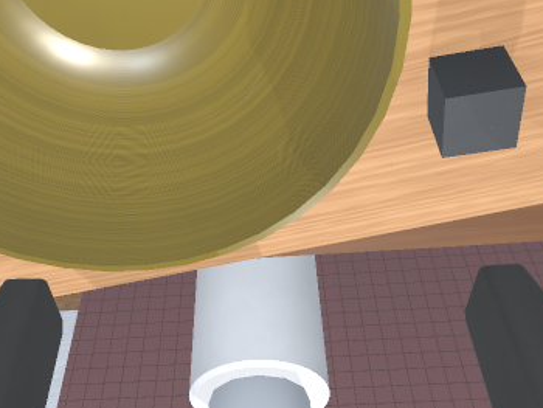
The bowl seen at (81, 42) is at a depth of 23 centimetres.
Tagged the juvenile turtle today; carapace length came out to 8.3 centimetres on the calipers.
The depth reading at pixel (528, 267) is 75 centimetres.
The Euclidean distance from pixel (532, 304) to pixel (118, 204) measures 16.7 centimetres.
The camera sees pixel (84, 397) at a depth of 65.2 centimetres.
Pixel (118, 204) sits 23.5 centimetres from the camera.
